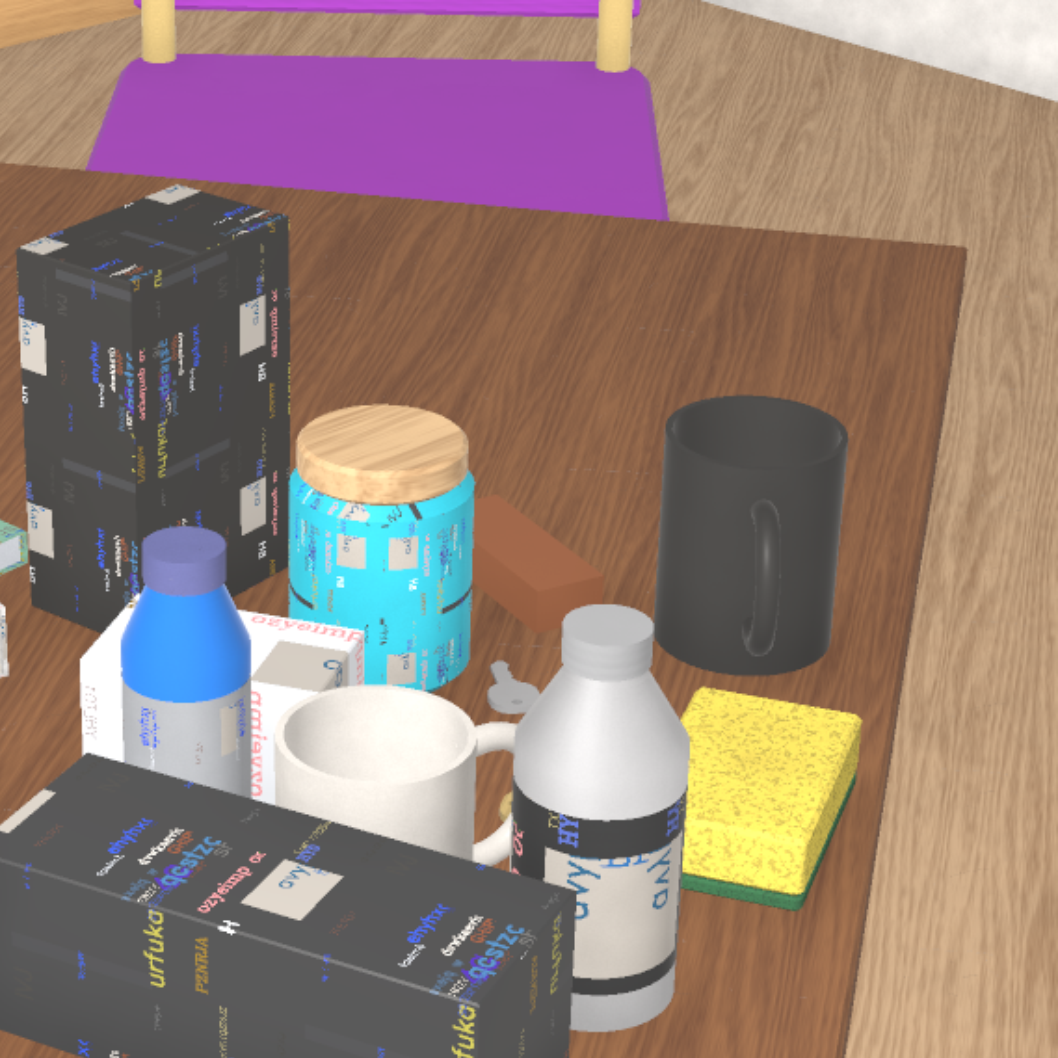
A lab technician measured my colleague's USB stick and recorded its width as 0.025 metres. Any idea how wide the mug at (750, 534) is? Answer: 0.07 metres
